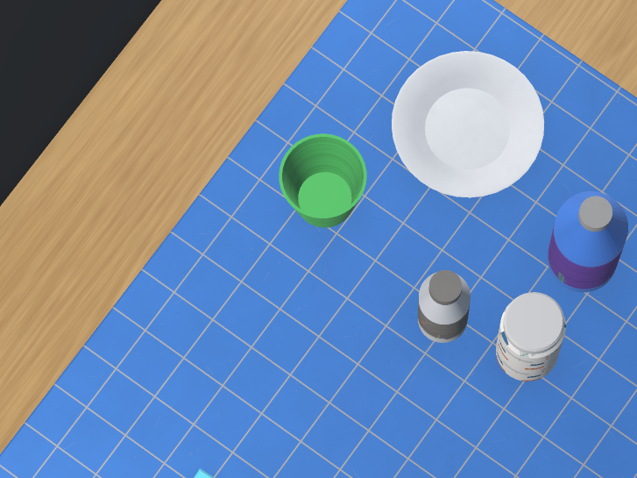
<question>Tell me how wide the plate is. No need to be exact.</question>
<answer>about 15 cm</answer>
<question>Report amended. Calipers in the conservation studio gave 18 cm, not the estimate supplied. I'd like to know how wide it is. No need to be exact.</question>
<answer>18 cm</answer>
